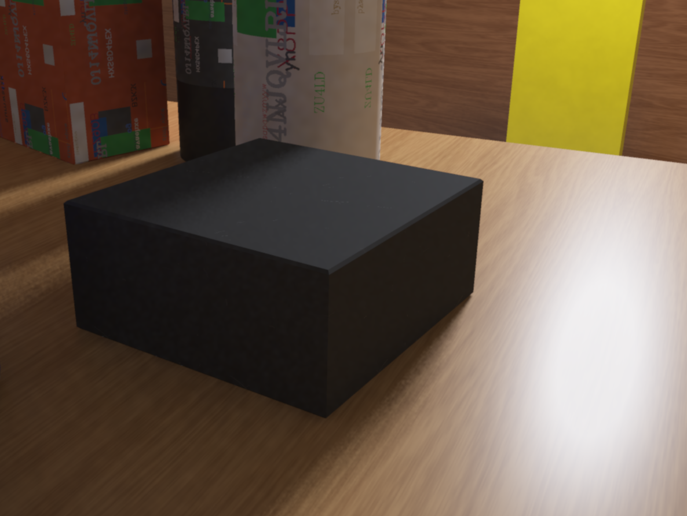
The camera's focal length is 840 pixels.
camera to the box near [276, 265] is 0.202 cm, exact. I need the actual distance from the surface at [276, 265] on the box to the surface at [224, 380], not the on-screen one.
0.041 metres.
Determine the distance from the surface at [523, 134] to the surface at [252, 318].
1.992 metres.
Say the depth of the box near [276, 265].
Roughly 0.202 metres. The 0.202 cm figure must have the wrong number or unit.
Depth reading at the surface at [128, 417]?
0.208 metres.
